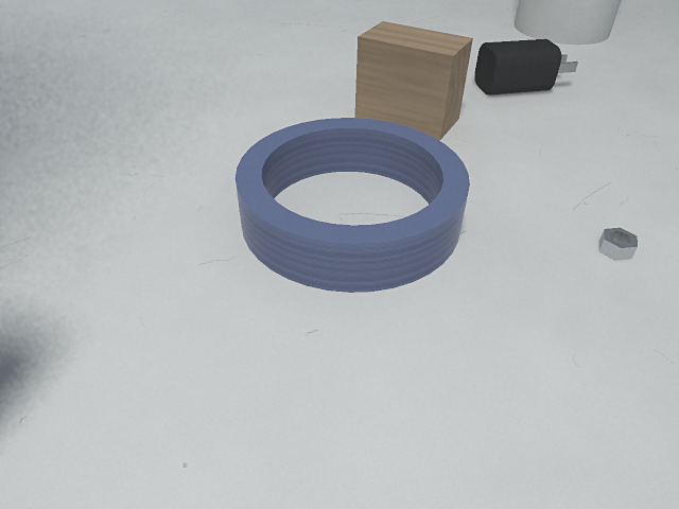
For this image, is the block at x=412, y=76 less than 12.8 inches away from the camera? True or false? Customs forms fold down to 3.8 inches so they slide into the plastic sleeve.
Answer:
True
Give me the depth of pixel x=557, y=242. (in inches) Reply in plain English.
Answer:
Close to 9 inches.
